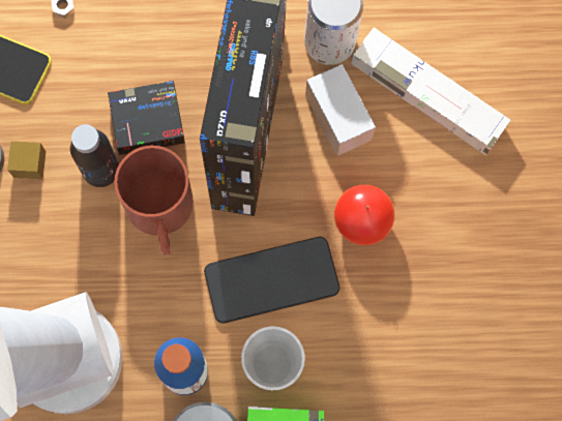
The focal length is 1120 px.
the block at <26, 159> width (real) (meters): 0.04
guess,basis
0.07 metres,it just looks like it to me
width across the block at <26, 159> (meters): 0.04
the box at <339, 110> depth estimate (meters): 1.36
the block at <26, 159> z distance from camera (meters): 1.36
